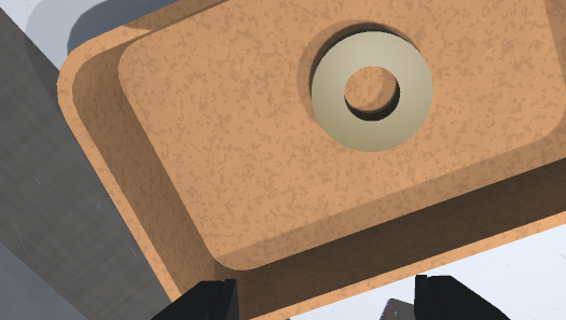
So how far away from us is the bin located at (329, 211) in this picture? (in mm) 362 mm.
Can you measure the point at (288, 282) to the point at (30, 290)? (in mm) 525 mm.
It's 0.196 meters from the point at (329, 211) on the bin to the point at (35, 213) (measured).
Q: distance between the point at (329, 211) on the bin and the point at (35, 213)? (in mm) 196 mm.
